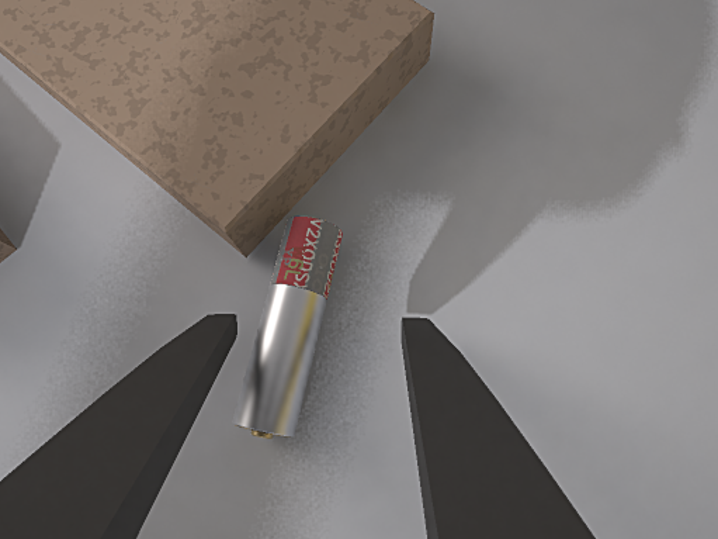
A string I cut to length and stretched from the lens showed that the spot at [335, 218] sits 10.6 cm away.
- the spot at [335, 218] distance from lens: 10.6 cm
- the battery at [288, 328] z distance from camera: 8.9 cm
